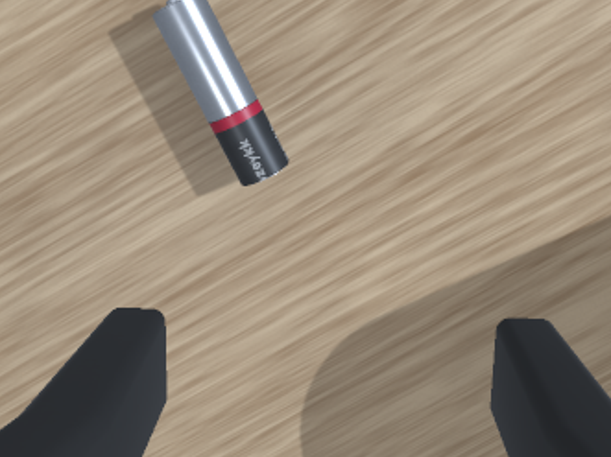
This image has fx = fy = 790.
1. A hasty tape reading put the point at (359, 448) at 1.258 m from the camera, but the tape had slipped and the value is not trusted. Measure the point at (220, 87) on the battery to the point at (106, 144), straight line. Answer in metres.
about 0.04 m
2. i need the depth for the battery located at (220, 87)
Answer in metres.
about 0.196 m
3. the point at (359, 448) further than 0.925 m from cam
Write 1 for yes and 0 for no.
0
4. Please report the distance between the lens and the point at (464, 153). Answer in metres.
about 0.215 m
